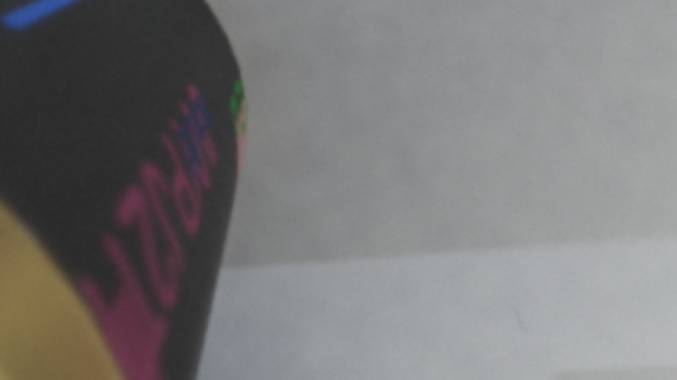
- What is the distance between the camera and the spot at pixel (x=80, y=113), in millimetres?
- Approx. 64 millimetres.
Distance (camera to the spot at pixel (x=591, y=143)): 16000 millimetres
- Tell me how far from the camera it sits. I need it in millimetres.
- I think there's been a mix-up: it looks like 159 millimetres, not 16000 millimetres.
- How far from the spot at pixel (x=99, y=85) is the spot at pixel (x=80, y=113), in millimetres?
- Approx. 8 millimetres.
